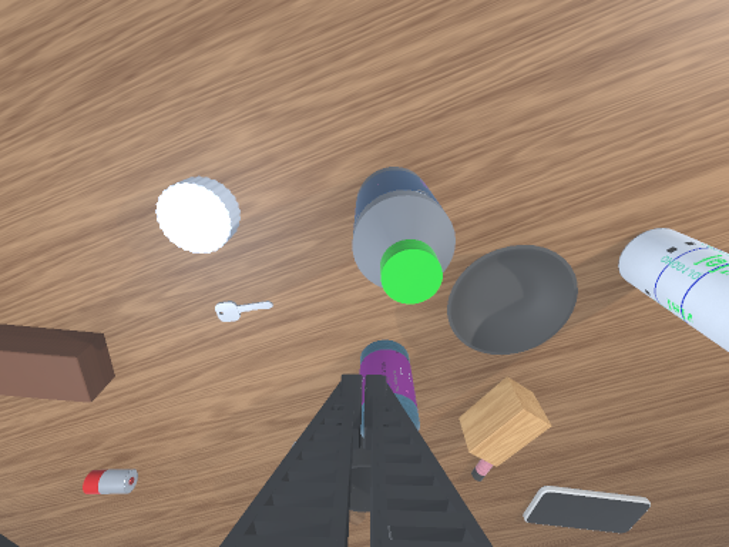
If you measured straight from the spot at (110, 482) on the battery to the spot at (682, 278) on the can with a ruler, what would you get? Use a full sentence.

A straight line from the spot at (110, 482) on the battery to the spot at (682, 278) on the can would be 23.9 inches long.

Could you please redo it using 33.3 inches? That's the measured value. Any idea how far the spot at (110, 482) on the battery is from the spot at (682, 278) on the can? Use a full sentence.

From the spot at (110, 482) on the battery to the spot at (682, 278) on the can it is 33.3 inches.

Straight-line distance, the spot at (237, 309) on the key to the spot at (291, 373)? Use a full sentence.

The Euclidean distance from the spot at (237, 309) on the key to the spot at (291, 373) measures 5.1 inches.

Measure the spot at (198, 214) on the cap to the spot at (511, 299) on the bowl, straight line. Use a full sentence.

Going straight from the spot at (198, 214) on the cap to the spot at (511, 299) on the bowl covers 15.2 inches.

